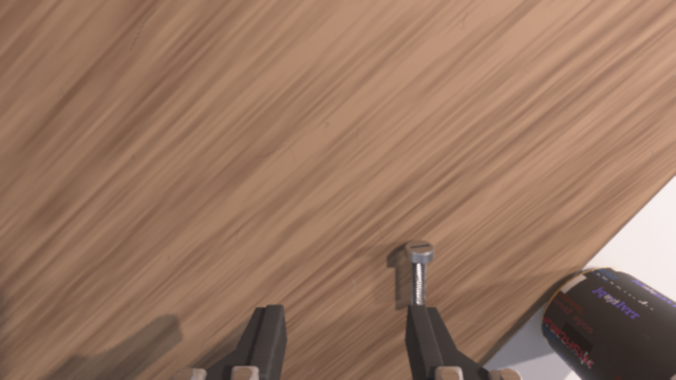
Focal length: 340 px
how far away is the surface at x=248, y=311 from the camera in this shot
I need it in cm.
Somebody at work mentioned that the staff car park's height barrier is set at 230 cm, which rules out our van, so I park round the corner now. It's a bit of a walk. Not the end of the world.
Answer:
18.3 cm
